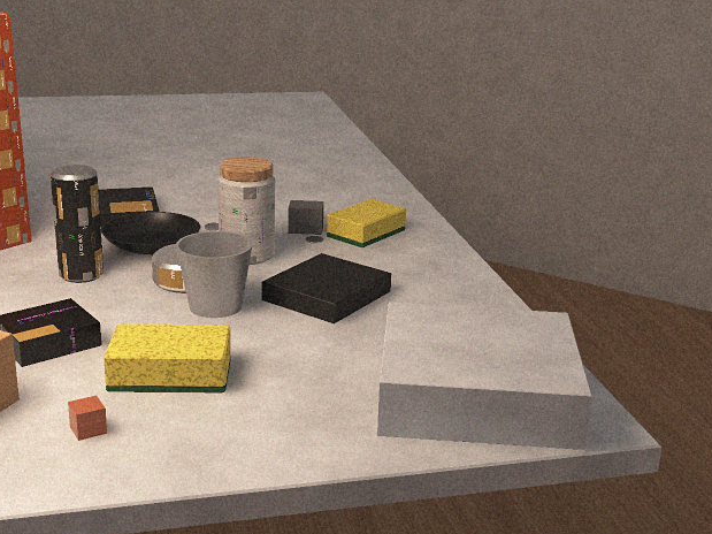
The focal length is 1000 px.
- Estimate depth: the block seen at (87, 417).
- approximately 875 millimetres
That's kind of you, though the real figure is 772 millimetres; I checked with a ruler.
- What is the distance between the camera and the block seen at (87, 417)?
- 772 millimetres
